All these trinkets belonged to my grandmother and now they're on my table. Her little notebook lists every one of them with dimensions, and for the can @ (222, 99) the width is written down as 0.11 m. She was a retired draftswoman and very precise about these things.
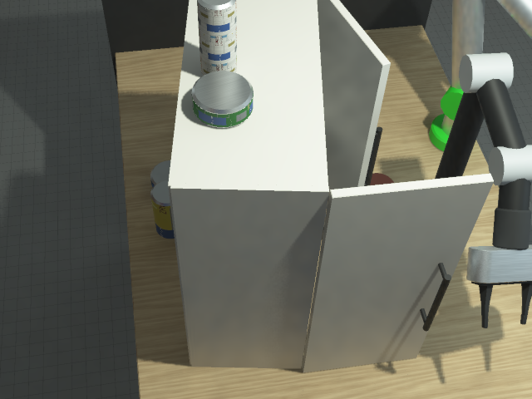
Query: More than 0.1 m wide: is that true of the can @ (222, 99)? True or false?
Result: True.
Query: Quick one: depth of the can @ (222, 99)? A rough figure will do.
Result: ~1.31 m.
